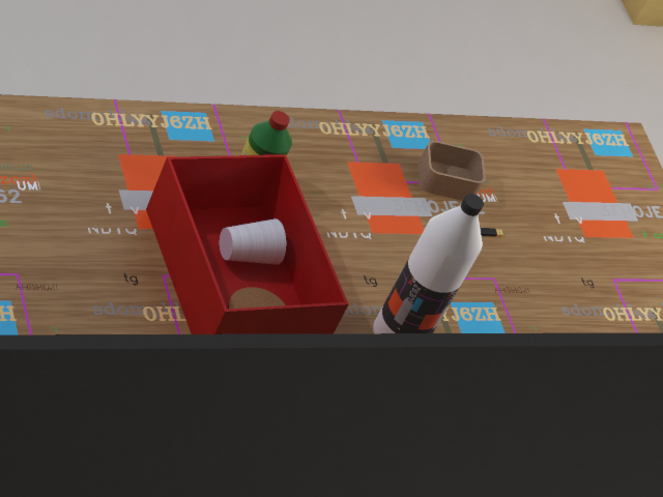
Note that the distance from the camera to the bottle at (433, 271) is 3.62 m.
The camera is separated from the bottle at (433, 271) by 3.62 m.
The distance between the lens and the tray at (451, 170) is 4.14 m.
